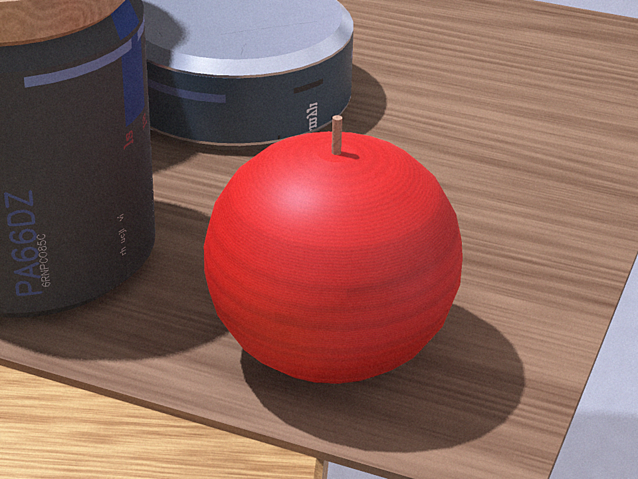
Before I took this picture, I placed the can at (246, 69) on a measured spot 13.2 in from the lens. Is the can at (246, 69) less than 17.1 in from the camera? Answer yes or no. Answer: yes
